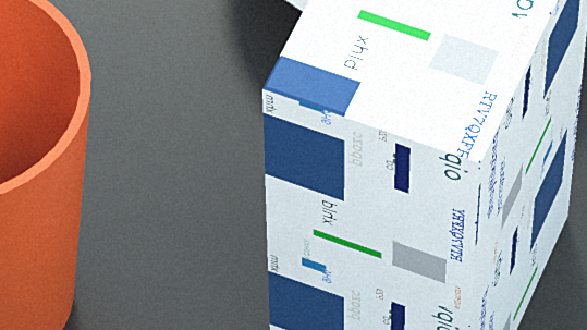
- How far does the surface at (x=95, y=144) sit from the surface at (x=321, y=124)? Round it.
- 19 cm
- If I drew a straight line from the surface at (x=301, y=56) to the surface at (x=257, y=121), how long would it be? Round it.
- 18 cm
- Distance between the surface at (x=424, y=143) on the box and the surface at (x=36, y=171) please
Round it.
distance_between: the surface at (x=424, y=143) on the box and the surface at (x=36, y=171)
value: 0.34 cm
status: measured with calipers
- Roughly 12 cm. The 0.34 cm figure must have the wrong number or unit.
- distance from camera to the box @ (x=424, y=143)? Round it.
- 88 cm
